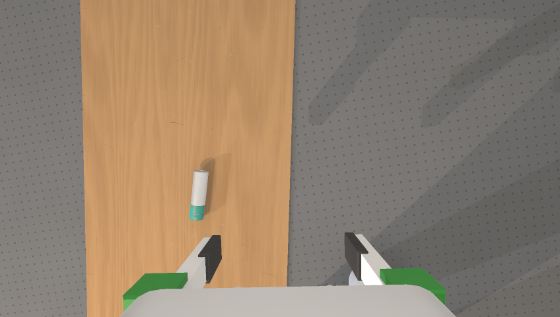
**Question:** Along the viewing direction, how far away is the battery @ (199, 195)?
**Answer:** about 24.1 cm

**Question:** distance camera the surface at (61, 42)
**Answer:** about 25.5 cm

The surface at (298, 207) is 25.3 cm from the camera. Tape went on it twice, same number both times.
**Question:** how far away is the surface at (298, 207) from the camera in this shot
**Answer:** 25.3 cm

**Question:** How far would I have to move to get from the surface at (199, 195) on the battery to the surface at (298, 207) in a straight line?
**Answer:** about 10.3 cm

